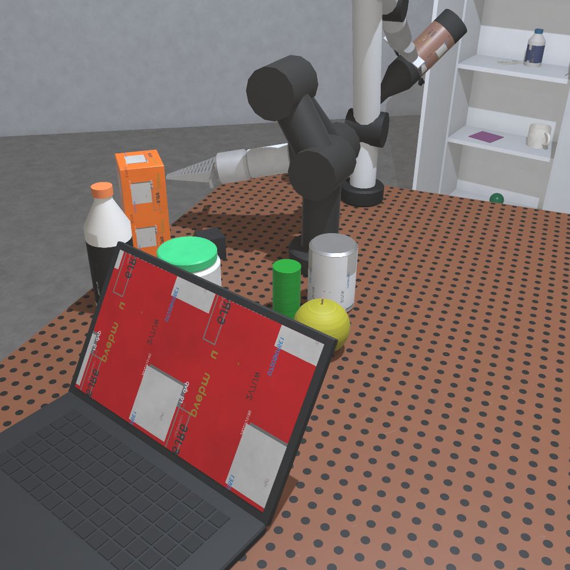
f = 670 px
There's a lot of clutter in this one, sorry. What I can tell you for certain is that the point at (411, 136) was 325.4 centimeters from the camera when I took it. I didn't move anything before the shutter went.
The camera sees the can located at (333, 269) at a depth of 87.4 centimeters.
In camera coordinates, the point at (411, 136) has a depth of 325.4 centimeters.
